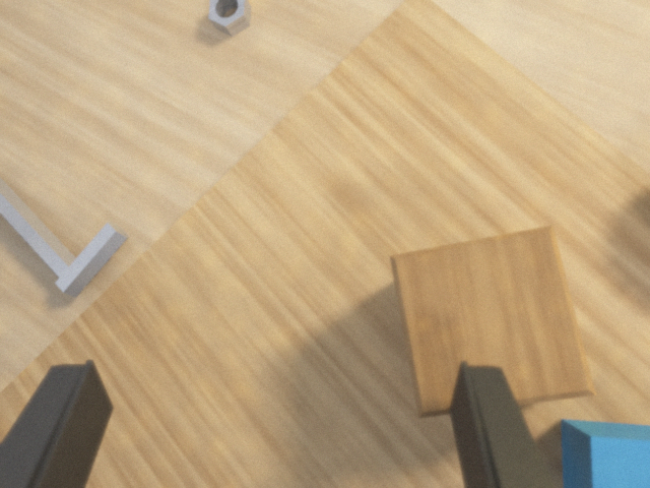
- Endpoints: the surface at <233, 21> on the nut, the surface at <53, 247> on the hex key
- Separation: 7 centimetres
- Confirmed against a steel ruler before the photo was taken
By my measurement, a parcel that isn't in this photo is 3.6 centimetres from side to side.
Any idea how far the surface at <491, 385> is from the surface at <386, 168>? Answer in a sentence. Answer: It comes to 6.1 centimetres.
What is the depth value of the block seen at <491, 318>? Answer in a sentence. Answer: That's 8.4 centimetres.
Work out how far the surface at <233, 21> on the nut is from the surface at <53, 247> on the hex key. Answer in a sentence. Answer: I get 7 centimetres.
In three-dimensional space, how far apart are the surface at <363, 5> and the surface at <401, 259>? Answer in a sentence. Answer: I get 7.3 centimetres.
